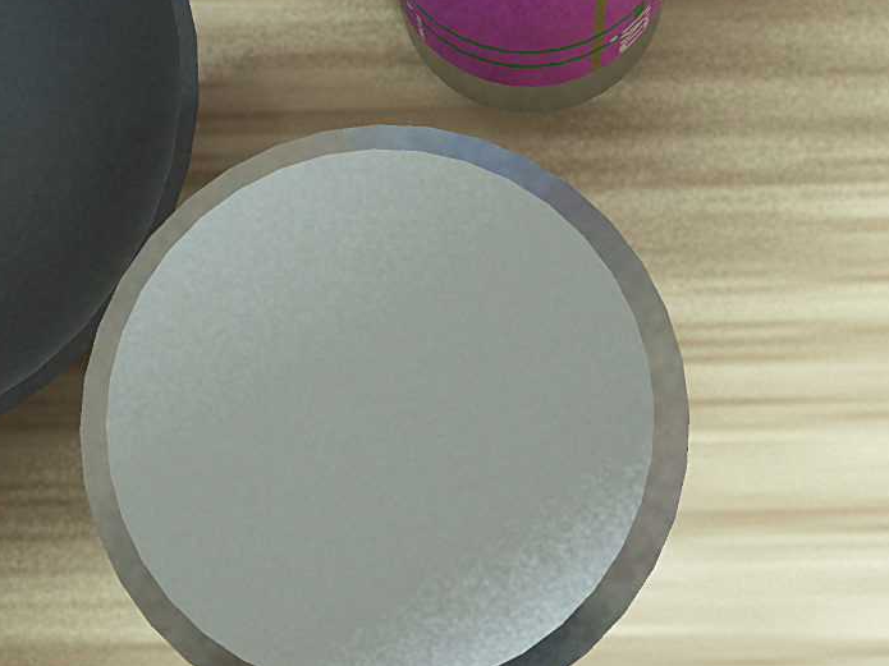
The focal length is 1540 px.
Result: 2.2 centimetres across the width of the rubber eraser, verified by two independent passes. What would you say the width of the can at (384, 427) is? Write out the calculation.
Depth ≈ 16.5 cm
Endpoints: (169, 643), (600, 213)
Size in pixels = √((600 - 169)² + (643 - 213)²) = 609 px
Physical size = depth × size in pixels / focal length = 16.5 × 609 / 1540 = 6.5 cm
